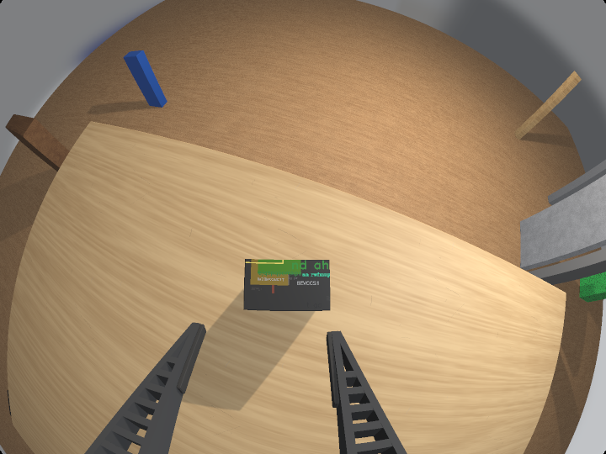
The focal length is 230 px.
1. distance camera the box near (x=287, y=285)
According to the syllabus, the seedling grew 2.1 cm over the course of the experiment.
The camera is 20.8 cm from the box near (x=287, y=285).
